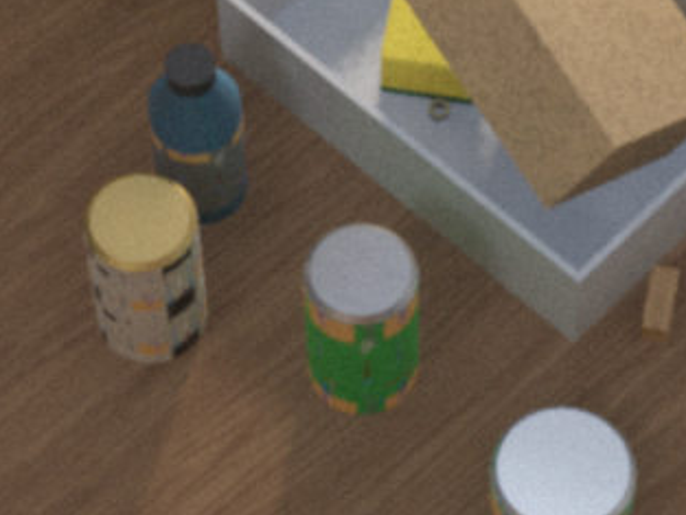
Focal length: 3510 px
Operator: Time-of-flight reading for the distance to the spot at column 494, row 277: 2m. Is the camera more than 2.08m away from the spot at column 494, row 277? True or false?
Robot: False.
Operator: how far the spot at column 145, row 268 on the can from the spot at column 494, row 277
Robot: 0.23m.
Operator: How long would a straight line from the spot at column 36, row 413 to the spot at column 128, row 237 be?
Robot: 0.14m.
